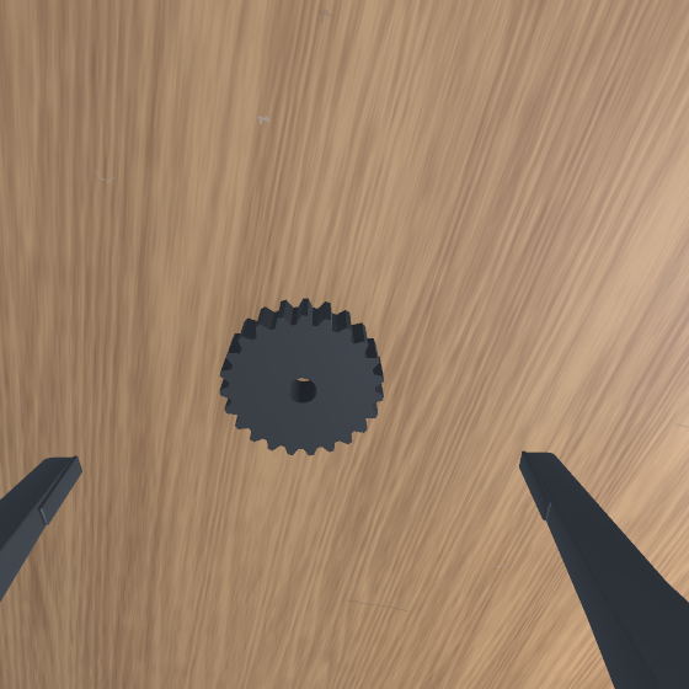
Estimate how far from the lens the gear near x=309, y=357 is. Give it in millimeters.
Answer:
approximately 130 mm
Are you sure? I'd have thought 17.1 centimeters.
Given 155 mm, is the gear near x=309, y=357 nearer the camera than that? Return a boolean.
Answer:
true
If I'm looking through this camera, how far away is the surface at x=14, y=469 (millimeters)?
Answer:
approximately 157 mm
